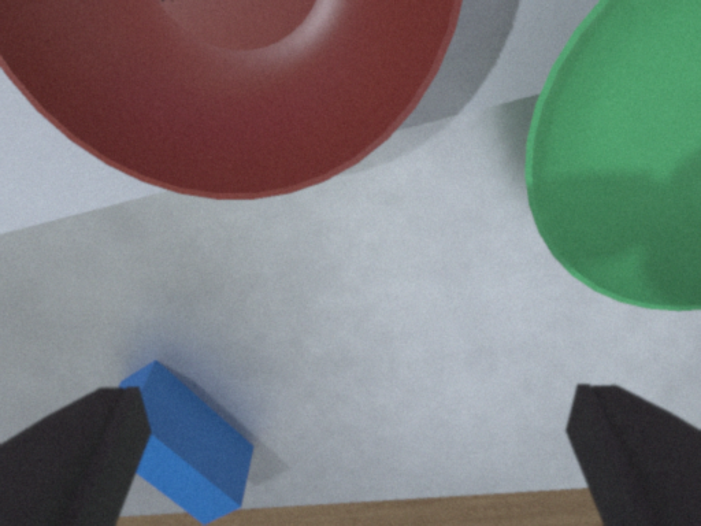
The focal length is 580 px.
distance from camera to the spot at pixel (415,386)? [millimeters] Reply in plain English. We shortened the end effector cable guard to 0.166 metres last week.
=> The range from the camera to the spot at pixel (415,386) is 375 mm.
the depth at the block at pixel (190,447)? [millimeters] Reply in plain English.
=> The camera depth at the block at pixel (190,447) is 354 mm.
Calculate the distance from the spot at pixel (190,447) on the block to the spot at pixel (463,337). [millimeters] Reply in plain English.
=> A straight line from the spot at pixel (190,447) on the block to the spot at pixel (463,337) would be 178 mm long.
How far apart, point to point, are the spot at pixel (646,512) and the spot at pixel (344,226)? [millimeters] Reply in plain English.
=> Going straight from the spot at pixel (646,512) to the spot at pixel (344,226) covers 250 mm.
